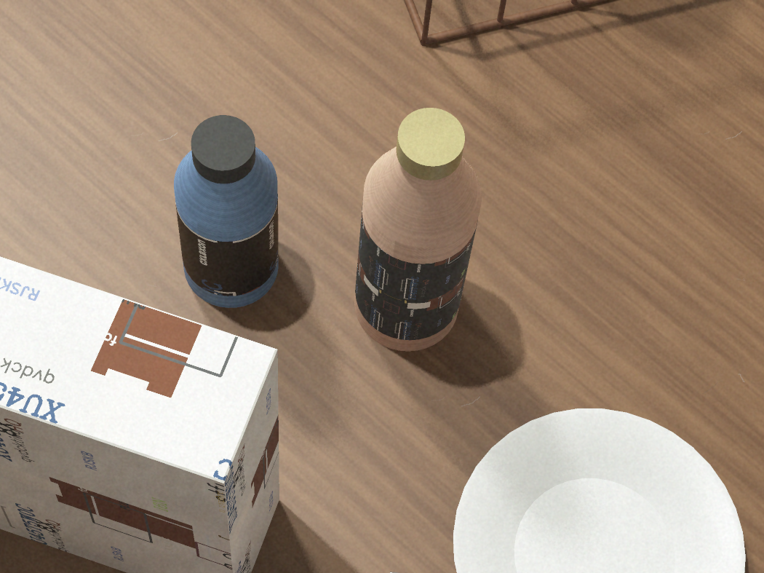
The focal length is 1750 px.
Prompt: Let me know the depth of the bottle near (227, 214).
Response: 84.2 cm

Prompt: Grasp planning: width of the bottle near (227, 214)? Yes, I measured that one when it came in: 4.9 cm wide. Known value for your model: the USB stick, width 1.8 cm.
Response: 4.9 cm

